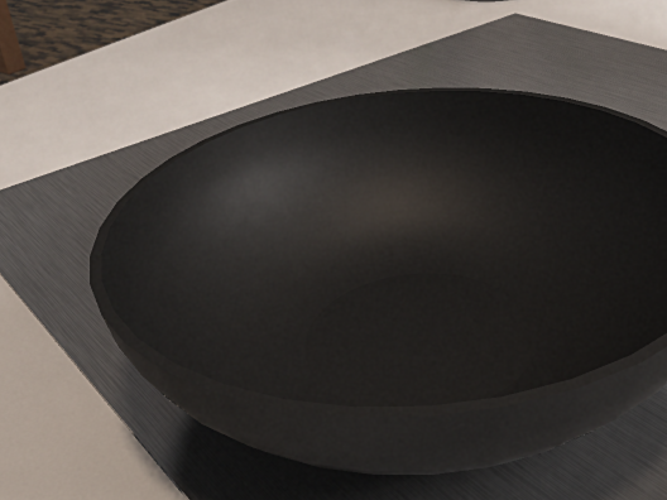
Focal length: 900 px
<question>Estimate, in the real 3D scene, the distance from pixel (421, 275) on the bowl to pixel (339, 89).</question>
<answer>It's about 195 mm.</answer>
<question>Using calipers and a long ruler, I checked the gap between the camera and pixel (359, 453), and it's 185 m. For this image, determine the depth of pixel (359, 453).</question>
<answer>185 m can't be right. It looks like about 185 mm.</answer>
